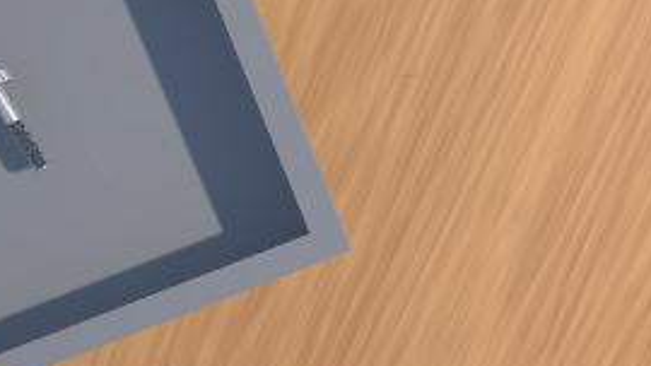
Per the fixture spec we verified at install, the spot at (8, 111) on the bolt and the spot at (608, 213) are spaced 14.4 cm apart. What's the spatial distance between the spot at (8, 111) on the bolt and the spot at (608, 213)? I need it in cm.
14.4
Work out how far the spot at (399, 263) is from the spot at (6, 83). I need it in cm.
10.2
